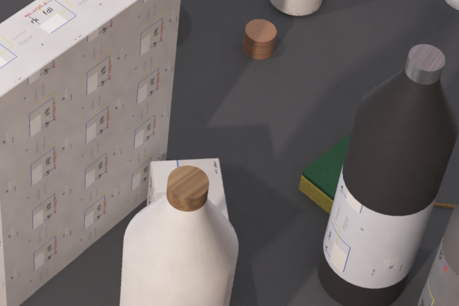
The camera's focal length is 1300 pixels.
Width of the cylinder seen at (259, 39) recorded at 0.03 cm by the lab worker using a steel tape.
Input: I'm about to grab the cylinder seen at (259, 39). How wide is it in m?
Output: That 0.03 cm doesn't fit this picture. I'd estimate 0.03 m.
